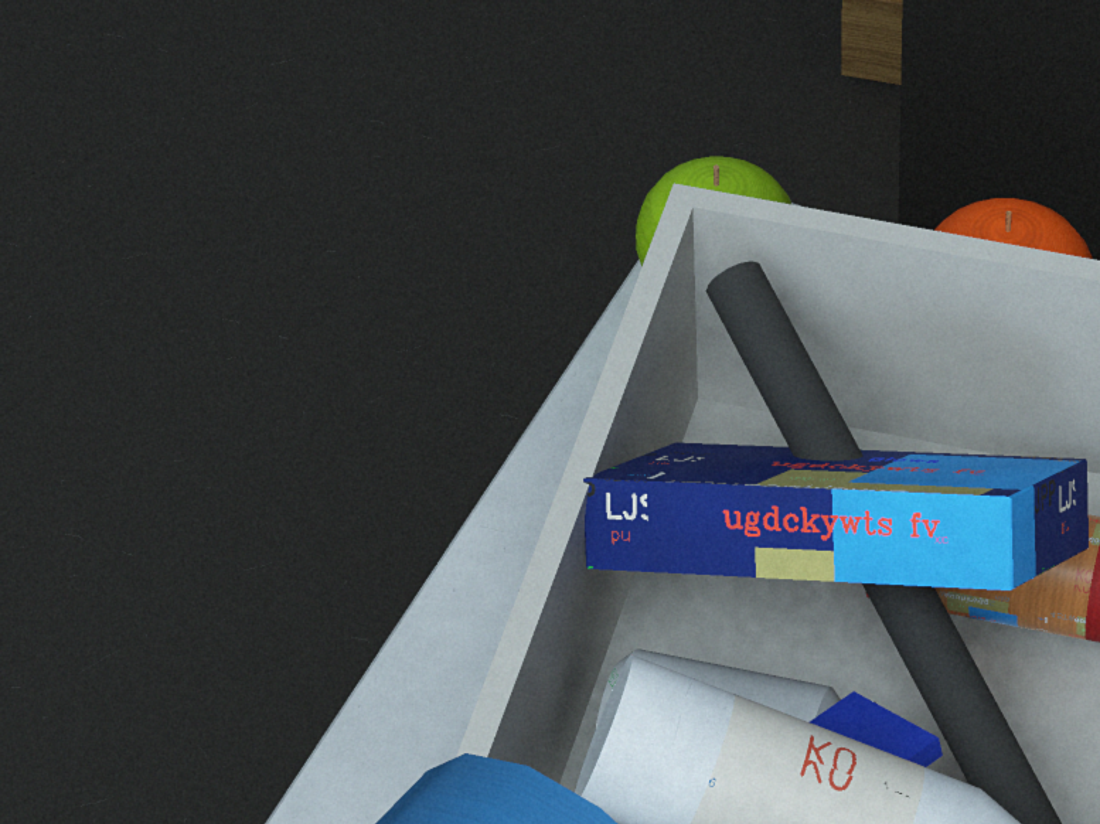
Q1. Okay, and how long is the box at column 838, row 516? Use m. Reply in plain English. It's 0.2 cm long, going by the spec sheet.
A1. That 0.2 cm doesn't fit this picture. I'd estimate 0.2m.

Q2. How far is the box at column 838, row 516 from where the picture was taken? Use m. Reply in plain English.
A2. The camera is 1.82m from the box at column 838, row 516.

